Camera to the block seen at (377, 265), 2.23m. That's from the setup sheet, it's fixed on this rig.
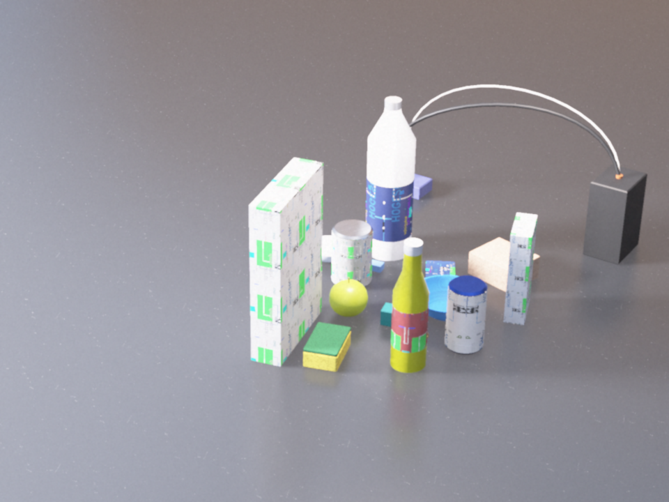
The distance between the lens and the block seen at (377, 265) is 2.23m.
